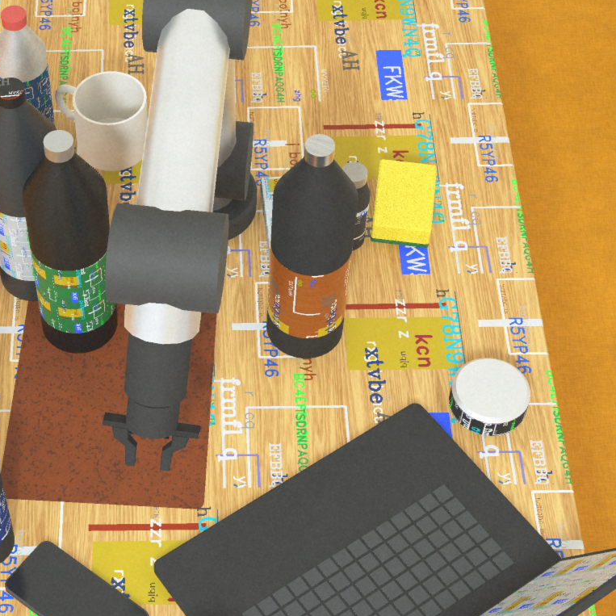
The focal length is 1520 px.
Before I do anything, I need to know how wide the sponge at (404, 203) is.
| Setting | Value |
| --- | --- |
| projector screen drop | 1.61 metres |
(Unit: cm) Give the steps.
Depth: about 181.9 cm
Edge pixels: (375, 200), (432, 206)
Size in pixels = sqrt((432 - 375)^2 + (206 - 200)^2) = 57 px
Real size = depth * size in pixels / focal length = 181.9 * 57 / 1520 = 6.8 cm
